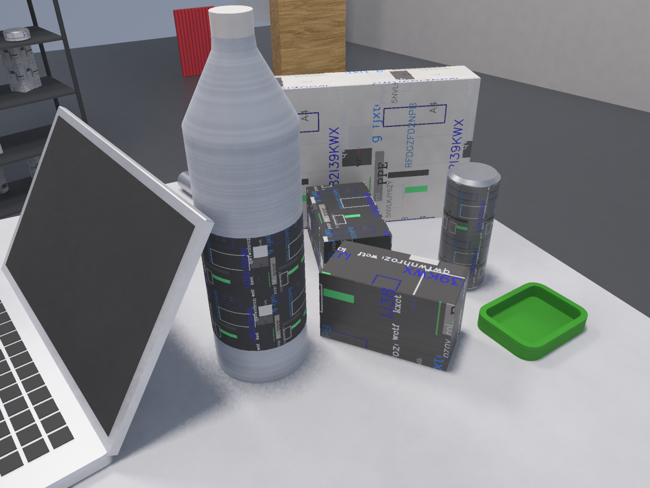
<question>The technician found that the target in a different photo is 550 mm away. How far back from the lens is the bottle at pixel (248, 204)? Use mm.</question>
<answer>It's roughly 418 mm from the lens.</answer>
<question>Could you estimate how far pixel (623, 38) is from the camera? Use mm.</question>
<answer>It's about 3060 mm away.</answer>
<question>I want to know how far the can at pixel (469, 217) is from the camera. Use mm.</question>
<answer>That's 578 mm.</answer>
